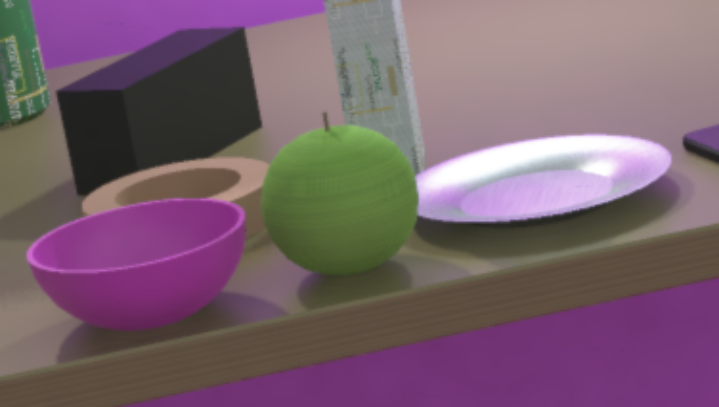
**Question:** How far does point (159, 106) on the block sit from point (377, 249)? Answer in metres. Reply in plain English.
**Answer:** Just about 0.31 metres.

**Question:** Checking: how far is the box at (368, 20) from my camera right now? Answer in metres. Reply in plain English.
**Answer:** Close to 1.43 metres.

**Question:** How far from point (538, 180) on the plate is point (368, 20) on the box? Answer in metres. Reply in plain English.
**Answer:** 0.13 metres or so.

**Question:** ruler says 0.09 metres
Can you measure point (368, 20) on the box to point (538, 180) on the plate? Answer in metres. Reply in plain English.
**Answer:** I get 0.09 metres.

